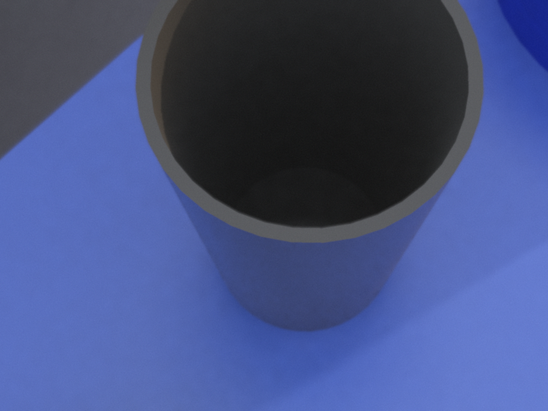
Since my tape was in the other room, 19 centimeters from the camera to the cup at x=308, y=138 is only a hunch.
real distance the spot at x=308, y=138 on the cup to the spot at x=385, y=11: 7.3 centimeters
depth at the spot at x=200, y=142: 33.9 centimeters
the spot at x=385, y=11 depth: 31.1 centimeters
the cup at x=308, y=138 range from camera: 37.8 centimeters
